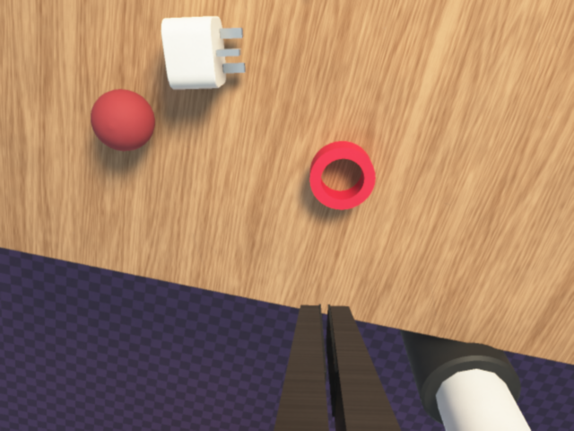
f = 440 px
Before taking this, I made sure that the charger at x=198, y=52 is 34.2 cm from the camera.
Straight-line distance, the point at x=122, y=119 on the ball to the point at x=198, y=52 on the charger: 8.8 cm.
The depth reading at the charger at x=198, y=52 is 34.2 cm.
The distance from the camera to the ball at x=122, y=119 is 36.8 cm.
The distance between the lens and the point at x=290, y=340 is 153.6 cm.
